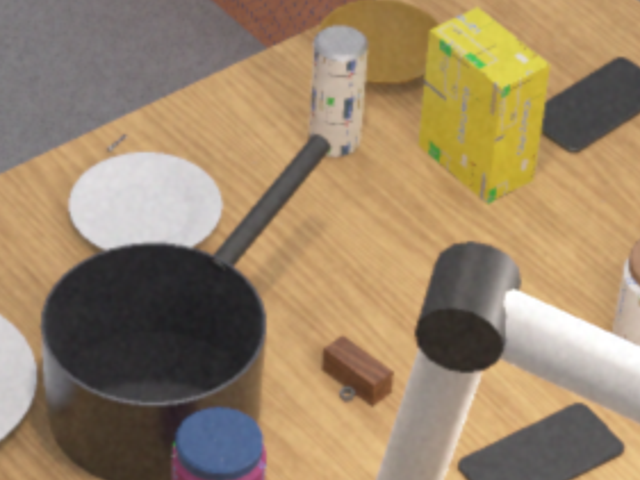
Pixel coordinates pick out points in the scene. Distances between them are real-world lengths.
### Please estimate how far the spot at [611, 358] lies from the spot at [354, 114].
From the spot at [611, 358] to the spot at [354, 114] it is 0.85 meters.

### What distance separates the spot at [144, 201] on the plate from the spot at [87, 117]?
The Euclidean distance from the spot at [144, 201] on the plate to the spot at [87, 117] measures 1.51 meters.

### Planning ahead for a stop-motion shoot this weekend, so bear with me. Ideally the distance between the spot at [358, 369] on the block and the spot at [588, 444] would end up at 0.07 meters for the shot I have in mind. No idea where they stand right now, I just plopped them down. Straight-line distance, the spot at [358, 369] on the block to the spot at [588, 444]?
Taking depth into account, the spot at [358, 369] on the block and the spot at [588, 444] are 0.22 meters apart.

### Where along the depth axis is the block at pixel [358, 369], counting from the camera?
In camera coordinates, the block at pixel [358, 369] has a depth of 2.38 meters.

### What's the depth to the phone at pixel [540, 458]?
Along the camera's viewing axis, the phone at pixel [540, 458] is 2.34 meters out.

